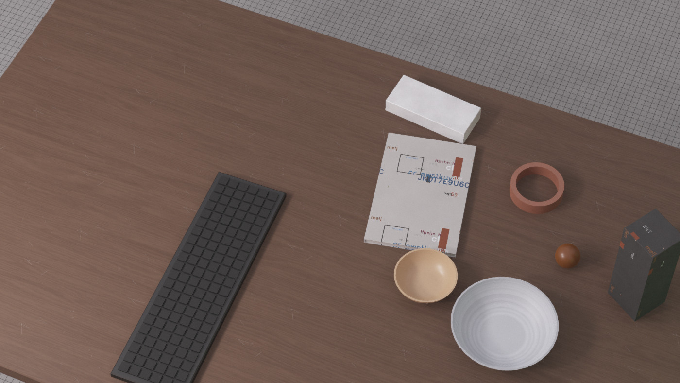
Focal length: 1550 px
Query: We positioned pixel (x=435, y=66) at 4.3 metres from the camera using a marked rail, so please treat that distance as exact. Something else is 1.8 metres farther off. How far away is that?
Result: 6.1 metres
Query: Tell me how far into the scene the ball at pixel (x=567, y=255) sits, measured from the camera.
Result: 2.9 metres
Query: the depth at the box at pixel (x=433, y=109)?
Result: 3.12 metres
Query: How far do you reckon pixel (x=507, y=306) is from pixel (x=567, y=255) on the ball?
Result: 0.15 metres
